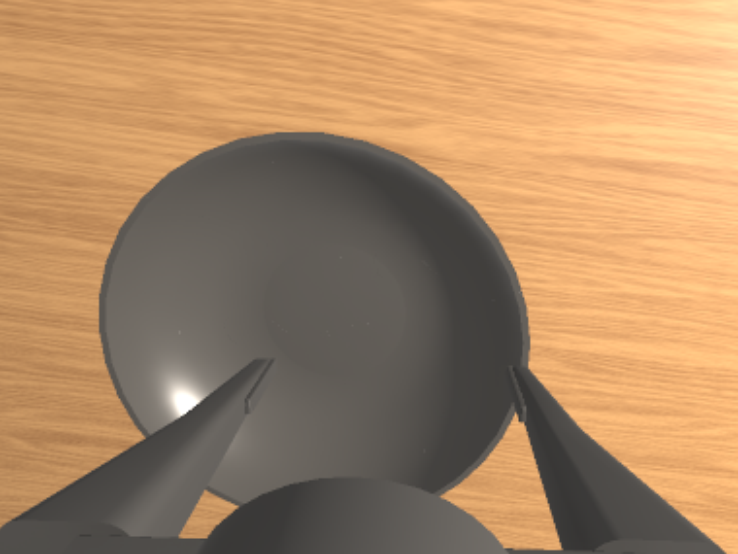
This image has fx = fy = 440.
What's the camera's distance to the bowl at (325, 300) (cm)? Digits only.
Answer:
22.8
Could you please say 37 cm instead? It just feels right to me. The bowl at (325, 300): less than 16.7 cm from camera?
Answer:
no
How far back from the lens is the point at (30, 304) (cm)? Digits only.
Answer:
25.8
